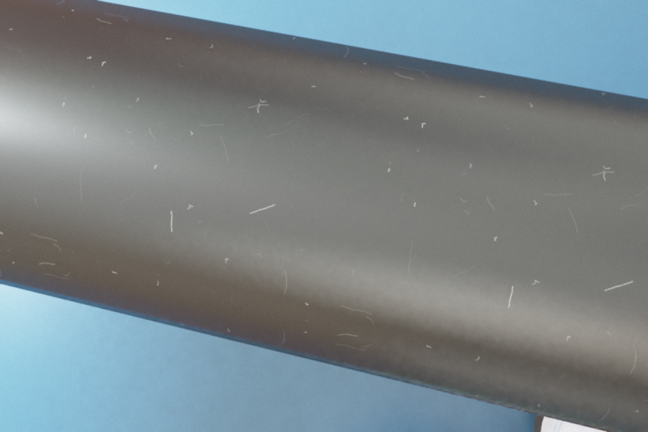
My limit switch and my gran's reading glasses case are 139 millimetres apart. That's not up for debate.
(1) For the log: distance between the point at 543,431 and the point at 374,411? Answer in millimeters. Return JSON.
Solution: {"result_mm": 95}
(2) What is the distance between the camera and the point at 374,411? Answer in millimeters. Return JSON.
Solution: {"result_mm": 435}
